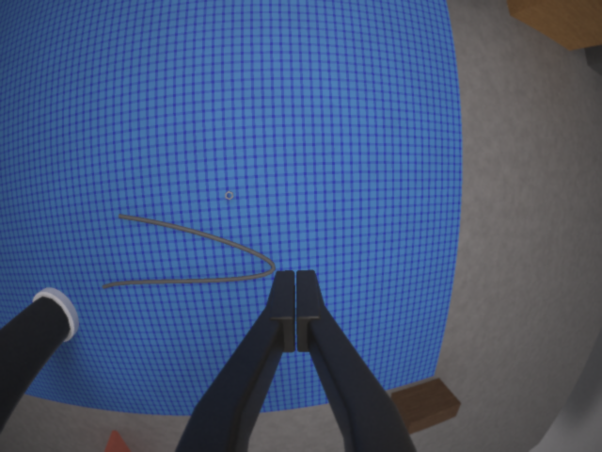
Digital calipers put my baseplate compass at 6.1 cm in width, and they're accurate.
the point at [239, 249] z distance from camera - 36.7 cm
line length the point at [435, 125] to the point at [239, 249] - 33.1 cm
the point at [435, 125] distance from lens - 37.7 cm
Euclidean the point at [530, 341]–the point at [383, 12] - 268.8 cm
